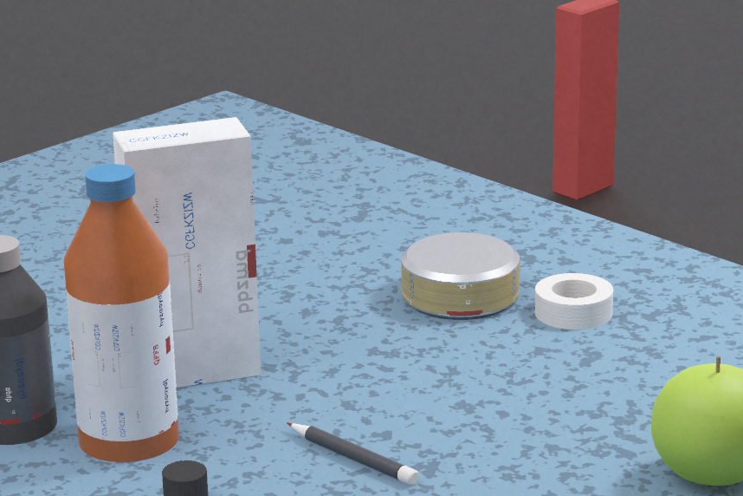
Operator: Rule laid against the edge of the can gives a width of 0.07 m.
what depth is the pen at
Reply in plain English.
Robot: That's 1.18 m.
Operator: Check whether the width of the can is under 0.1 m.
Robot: Yes.
